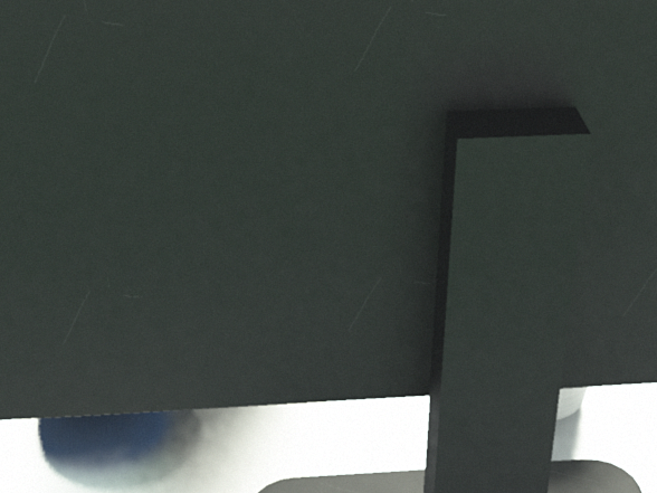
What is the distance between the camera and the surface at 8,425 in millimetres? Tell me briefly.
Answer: The depth is 855 millimeters.
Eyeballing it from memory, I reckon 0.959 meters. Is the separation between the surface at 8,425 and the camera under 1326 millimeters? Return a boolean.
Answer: true
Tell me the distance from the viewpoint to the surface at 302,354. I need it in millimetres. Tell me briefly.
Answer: I'd say 651 millimeters.
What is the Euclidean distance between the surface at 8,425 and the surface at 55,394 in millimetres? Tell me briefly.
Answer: approx 221 millimeters
